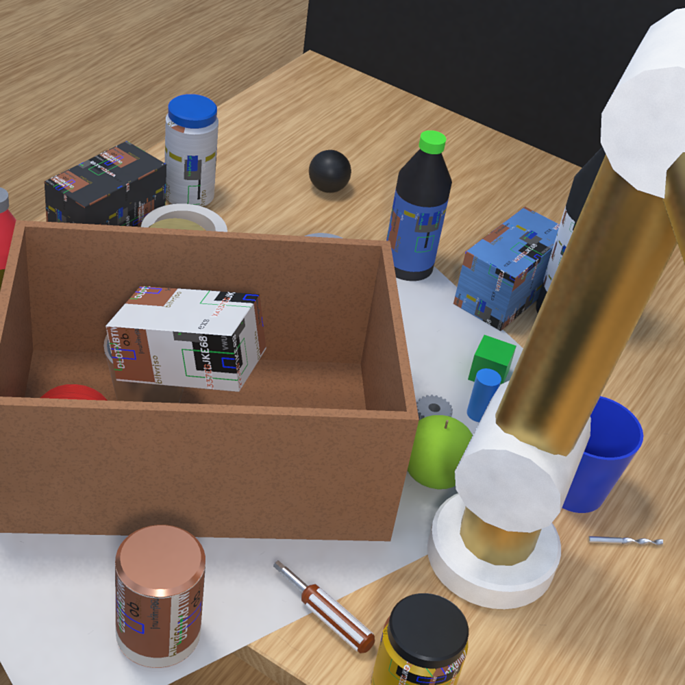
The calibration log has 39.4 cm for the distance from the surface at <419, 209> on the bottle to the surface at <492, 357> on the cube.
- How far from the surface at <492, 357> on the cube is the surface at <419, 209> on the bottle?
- 39.4 cm
